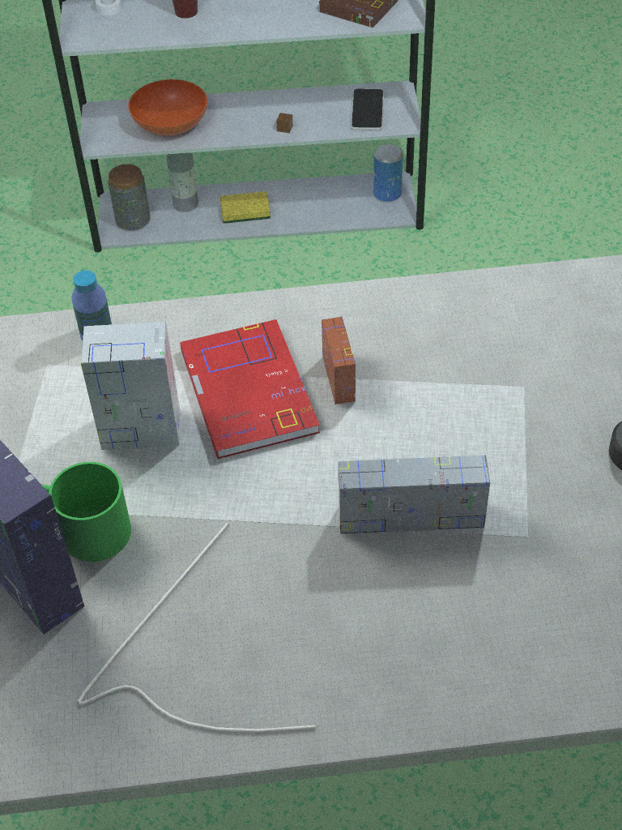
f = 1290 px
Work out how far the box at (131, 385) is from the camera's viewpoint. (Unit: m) 1.54 metres
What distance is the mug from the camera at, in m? 1.56 metres
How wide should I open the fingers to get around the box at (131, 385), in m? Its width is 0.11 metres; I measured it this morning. 0.11 metres
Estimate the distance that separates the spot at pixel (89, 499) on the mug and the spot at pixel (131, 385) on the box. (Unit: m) 0.15 metres
